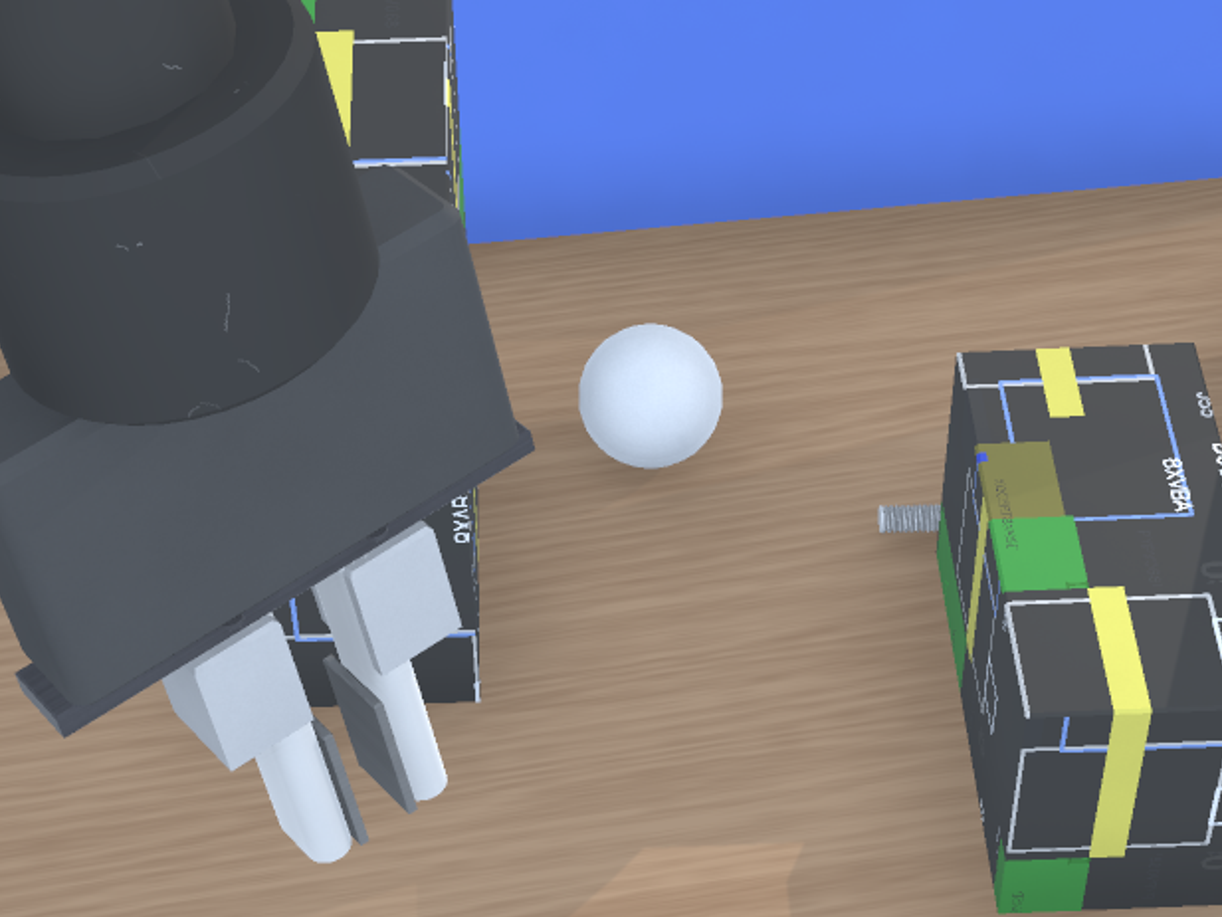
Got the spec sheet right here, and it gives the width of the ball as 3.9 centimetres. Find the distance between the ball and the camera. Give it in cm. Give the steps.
Actual span = 3.9 cm (from the question)
Opposite edges: (579, 396), (721, 396)
Span in pixels = 721 - 579 = 142 px
Focal length ≈ 2980 px
Distance from the camera = focal length * actual span / span in pixels = 2980 * 3.9 / 142 = 81.8 cm
